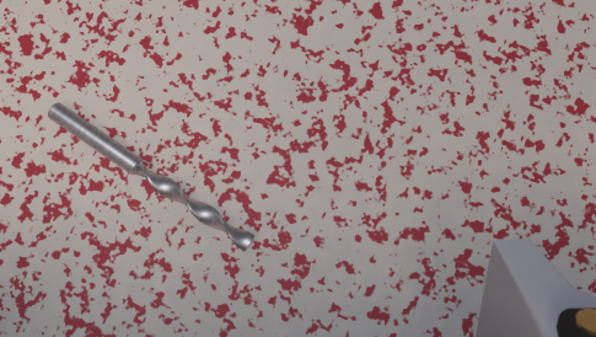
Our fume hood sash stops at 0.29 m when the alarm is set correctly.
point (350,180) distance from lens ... 0.18 m.
